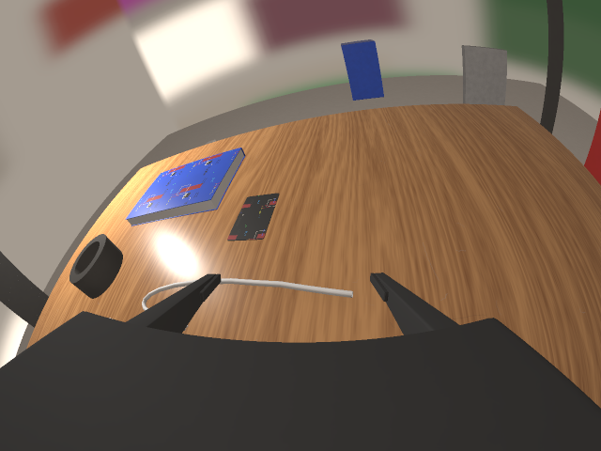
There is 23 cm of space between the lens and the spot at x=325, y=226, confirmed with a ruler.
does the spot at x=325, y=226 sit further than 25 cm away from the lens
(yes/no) No
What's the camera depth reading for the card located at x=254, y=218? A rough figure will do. 27 cm
